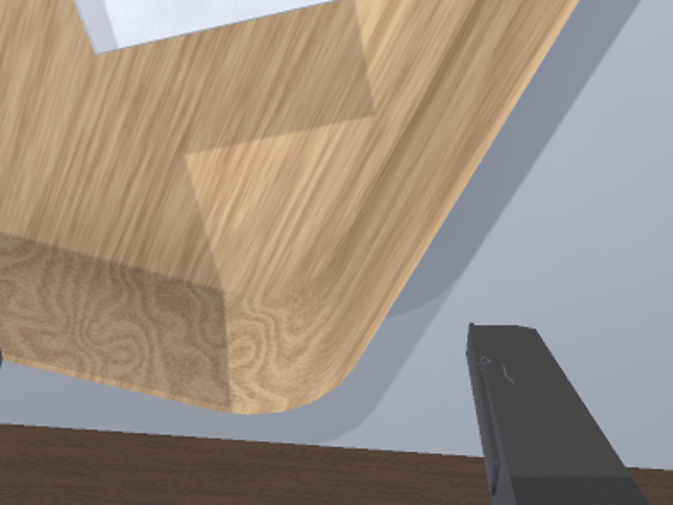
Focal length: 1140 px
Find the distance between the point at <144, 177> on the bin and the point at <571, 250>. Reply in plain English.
Somewhere around 148 millimetres.

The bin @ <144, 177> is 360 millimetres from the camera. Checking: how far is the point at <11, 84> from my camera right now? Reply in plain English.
That's 334 millimetres.

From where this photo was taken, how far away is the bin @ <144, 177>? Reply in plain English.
The depth is 360 millimetres.

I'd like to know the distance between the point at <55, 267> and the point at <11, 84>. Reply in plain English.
67 millimetres

